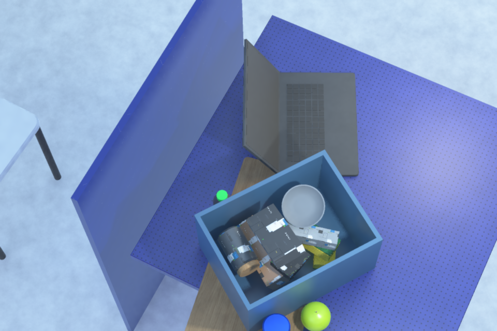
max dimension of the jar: 0.14 meters
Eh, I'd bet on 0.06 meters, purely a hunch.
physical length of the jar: 0.14 meters
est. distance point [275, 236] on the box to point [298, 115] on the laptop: 0.52 meters
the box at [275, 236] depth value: 2.67 meters
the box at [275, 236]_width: 0.09 meters
